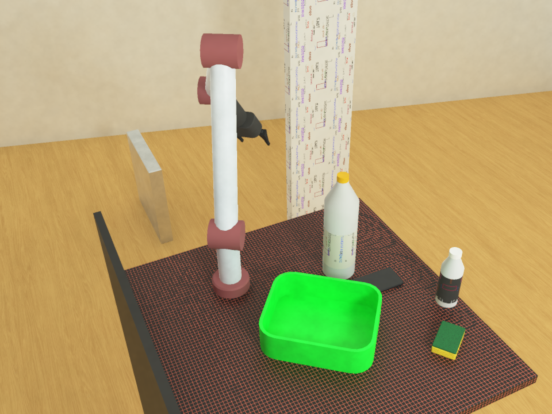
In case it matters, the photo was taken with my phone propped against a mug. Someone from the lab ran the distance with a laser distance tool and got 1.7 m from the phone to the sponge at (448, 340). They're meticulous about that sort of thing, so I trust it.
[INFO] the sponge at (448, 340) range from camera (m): 1.7
